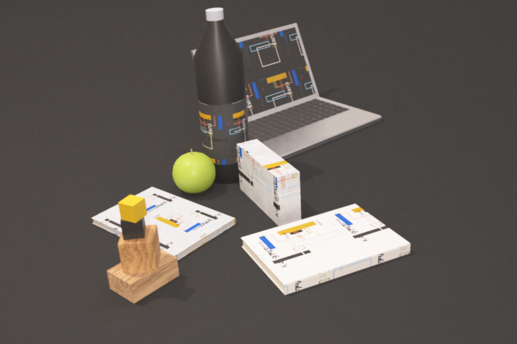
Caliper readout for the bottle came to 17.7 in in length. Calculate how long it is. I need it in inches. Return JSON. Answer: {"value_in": 17.7}
